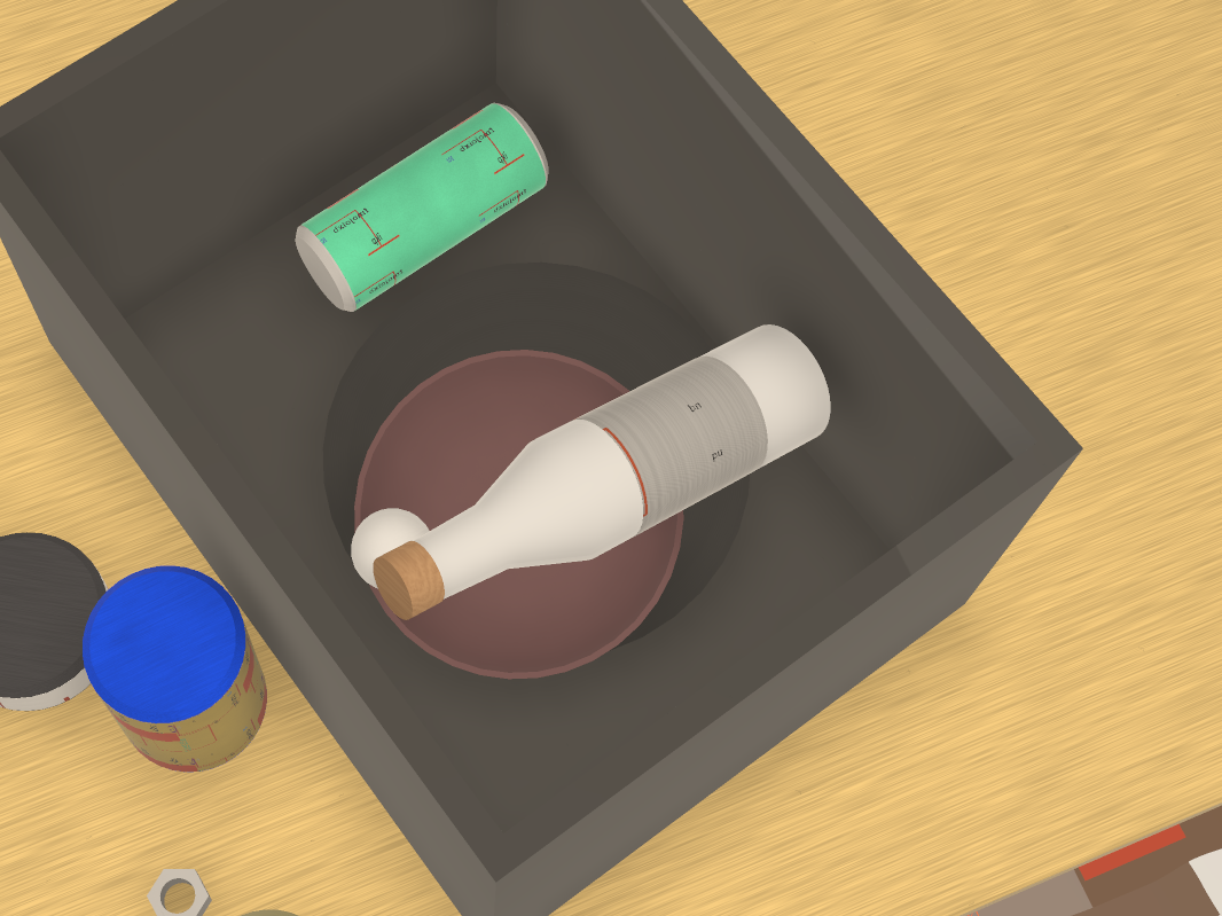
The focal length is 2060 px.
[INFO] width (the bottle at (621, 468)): 58 millimetres
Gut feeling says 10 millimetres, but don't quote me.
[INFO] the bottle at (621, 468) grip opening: 58 millimetres
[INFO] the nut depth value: 987 millimetres
